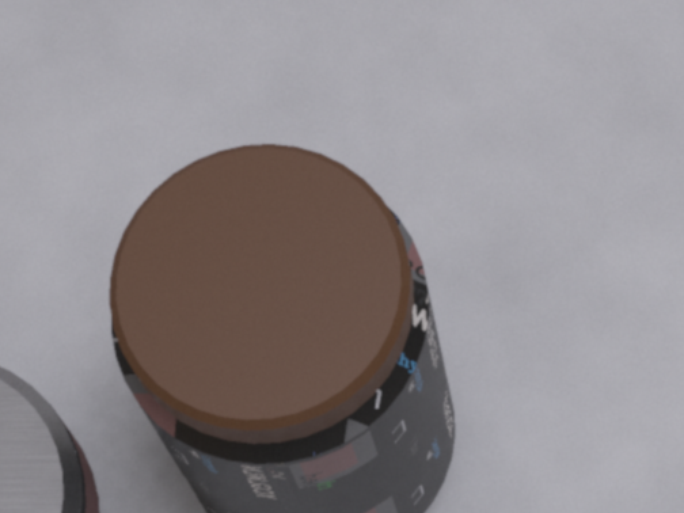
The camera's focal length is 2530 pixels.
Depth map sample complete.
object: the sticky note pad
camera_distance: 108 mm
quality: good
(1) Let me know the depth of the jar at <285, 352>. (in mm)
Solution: 583
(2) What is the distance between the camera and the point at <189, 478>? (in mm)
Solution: 651
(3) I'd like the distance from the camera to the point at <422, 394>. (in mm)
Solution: 621
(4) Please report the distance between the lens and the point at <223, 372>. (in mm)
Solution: 583
